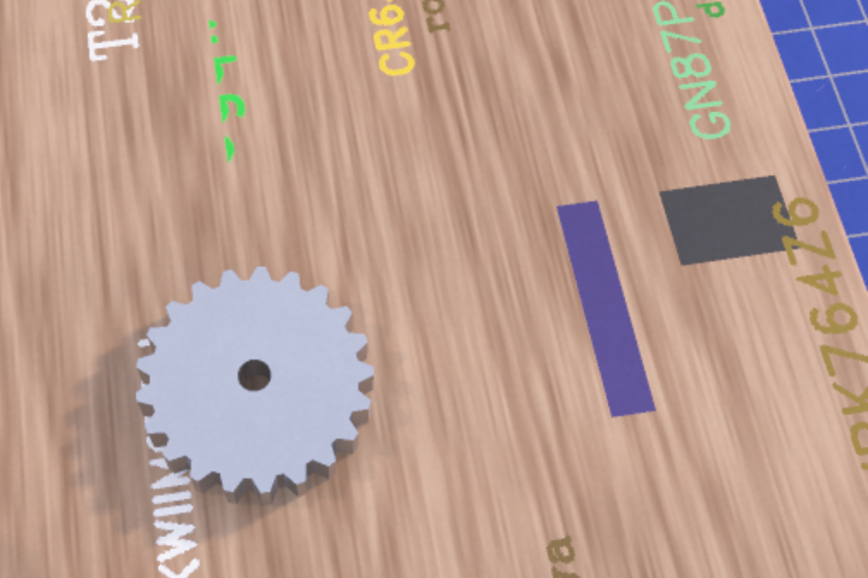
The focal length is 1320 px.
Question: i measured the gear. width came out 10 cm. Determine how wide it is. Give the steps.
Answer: True size = 10.0 cm (given)
Answer: 10.0 cm
